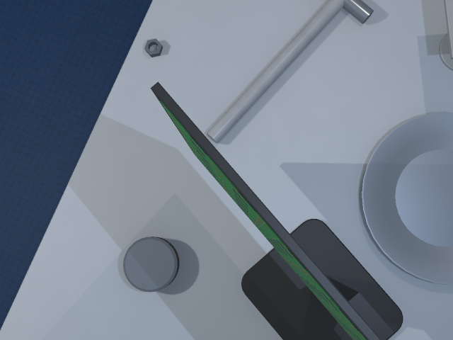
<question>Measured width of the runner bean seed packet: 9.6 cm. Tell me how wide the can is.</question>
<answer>~8.7 cm</answer>
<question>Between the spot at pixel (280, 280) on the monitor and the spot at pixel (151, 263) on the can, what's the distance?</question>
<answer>~20.5 cm</answer>
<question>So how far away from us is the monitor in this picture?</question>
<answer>~86.3 cm</answer>
